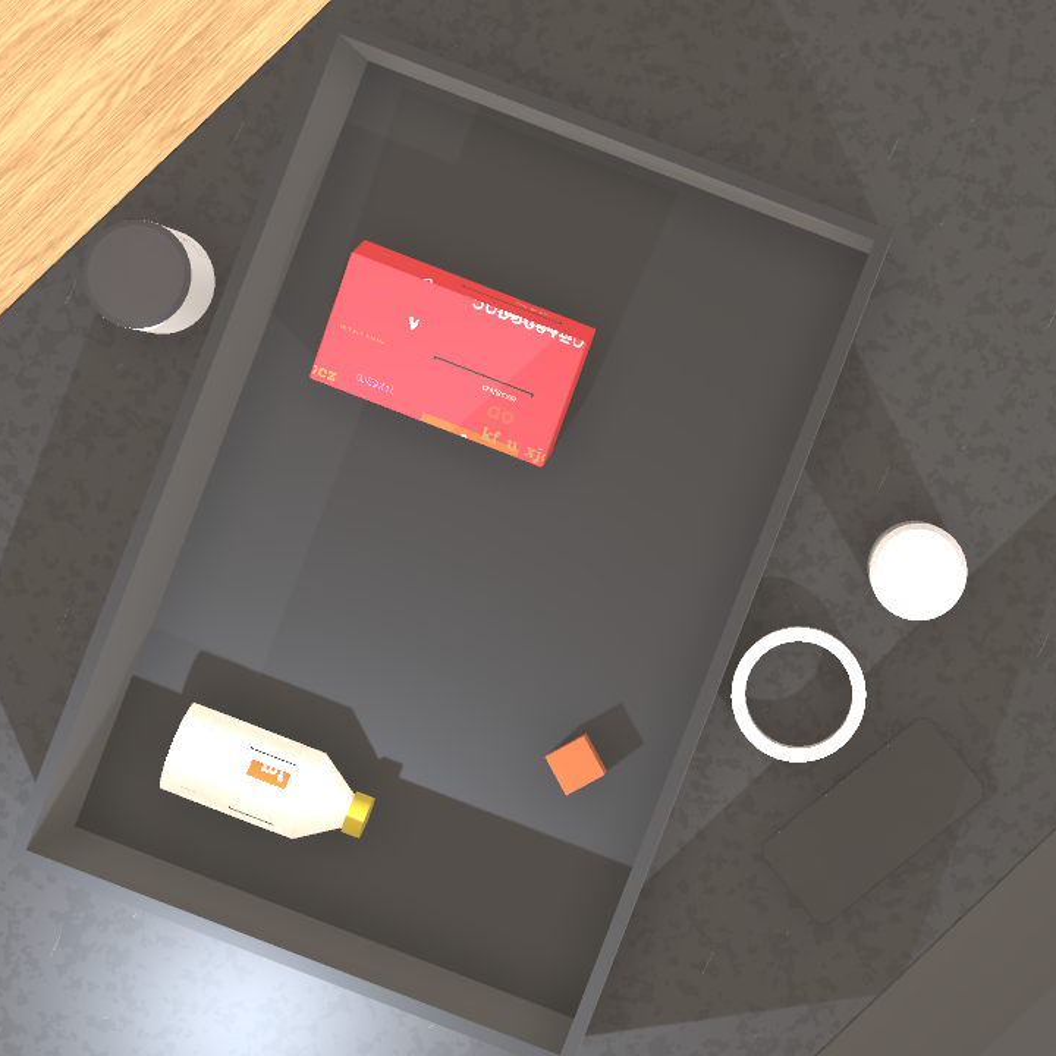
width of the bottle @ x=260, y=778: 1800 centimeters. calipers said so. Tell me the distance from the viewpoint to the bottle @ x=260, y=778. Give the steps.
1800 centimeters can't be right, so I'll go by the picture.
Physical size: about 6.4 cm
Opposite edges: (253, 824), (286, 737)
Size in the image = sqrt((286 - 253)^2 + (824 - 737)^2) = 93 px
Focal length: about 3820 px
Depth = focal length * physical size / size in the image = 3820 * 6.4 / 93 = 262.9 cm
